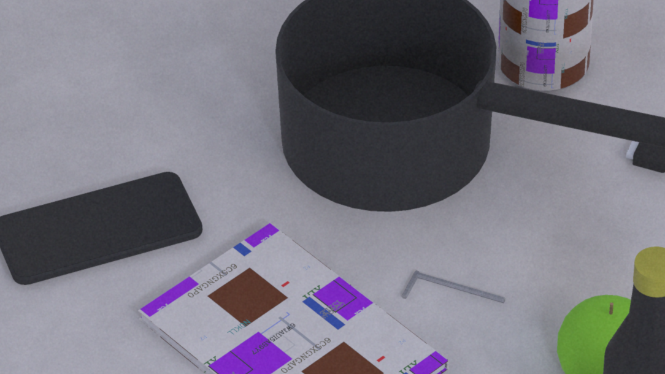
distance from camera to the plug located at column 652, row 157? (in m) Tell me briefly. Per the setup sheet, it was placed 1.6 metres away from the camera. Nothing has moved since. 1.6 metres.
